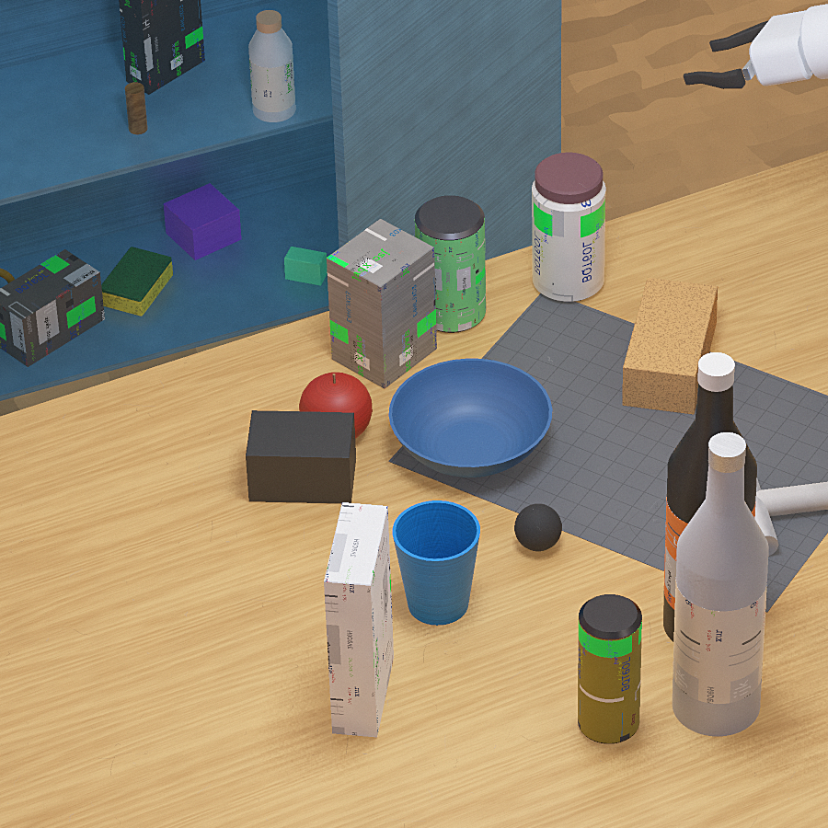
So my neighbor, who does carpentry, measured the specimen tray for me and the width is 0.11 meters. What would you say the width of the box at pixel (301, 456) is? My estimate is 0.1 meters.
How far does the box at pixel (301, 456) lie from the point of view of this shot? Roughly 3.35 meters from the viewpoint.
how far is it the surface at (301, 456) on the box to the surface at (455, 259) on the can I'd say 0.27 meters.
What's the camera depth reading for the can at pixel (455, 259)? About 3.5 meters.
